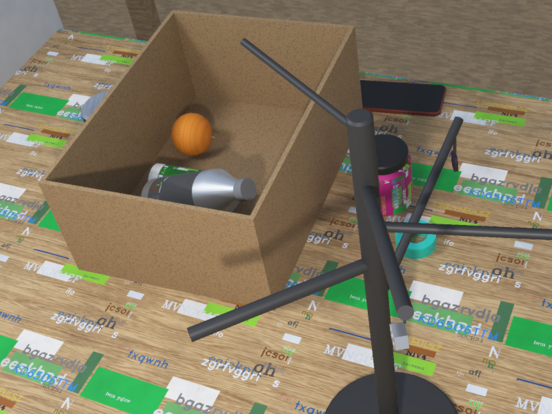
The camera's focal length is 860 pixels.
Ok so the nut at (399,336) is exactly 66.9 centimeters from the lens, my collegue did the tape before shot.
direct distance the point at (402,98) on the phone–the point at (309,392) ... 71.5 centimeters
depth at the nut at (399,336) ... 66.9 centimeters
